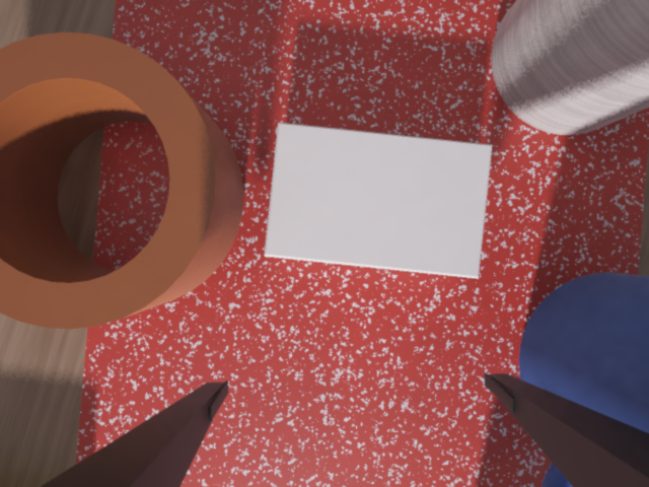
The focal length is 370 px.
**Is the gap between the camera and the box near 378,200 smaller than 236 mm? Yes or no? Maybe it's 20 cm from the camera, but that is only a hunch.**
Yes.

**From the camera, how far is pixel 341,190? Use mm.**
Pixel 341,190 is at a depth of 161 mm.

